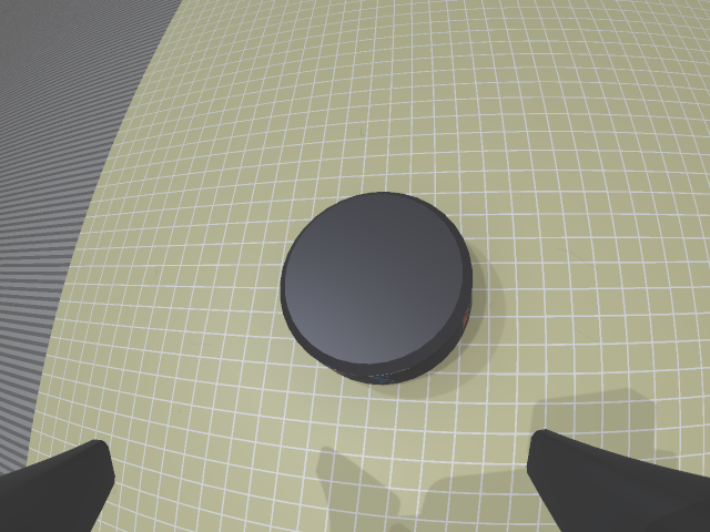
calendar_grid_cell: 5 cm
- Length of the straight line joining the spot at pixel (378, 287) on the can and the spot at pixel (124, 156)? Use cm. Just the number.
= 24.8
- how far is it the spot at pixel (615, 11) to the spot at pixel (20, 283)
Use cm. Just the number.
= 158.5
